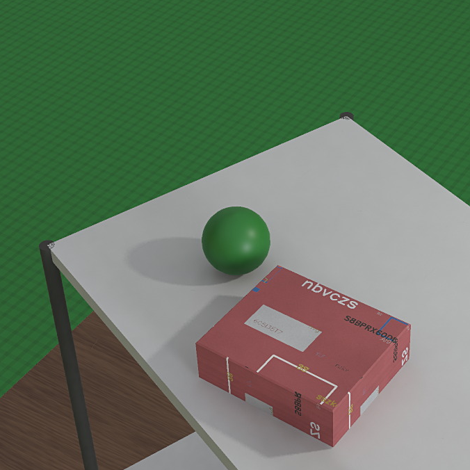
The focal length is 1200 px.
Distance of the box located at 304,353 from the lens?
60.9 cm.
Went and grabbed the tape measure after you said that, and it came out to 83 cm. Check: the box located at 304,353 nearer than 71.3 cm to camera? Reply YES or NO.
NO.
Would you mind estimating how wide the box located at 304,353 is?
12.2 cm.
